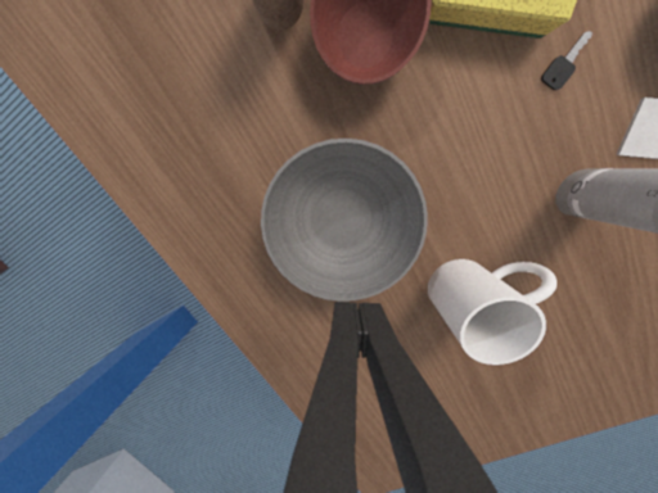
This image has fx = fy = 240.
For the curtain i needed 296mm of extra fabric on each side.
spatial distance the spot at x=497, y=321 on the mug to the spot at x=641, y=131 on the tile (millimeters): 234
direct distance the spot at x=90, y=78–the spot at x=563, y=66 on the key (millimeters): 470
